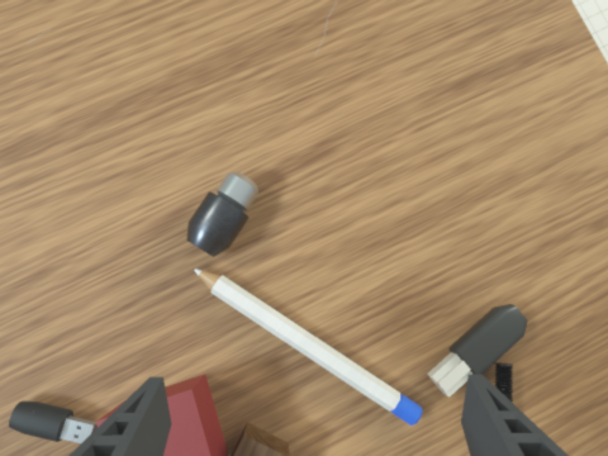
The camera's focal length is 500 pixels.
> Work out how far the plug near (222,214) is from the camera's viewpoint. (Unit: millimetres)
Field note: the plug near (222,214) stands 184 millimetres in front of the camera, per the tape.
184 millimetres
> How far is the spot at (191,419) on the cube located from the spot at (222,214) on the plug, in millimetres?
71 millimetres
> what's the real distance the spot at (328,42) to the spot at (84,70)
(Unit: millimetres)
103 millimetres
